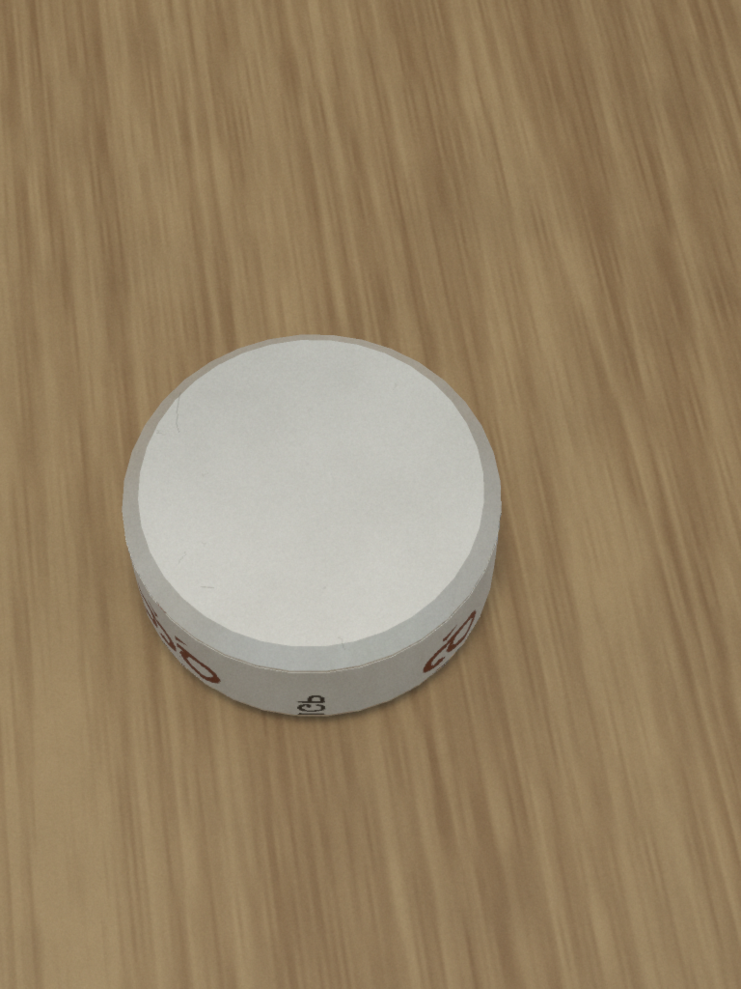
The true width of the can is 0.083 m.
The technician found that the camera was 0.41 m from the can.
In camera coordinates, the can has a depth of 0.41 m.
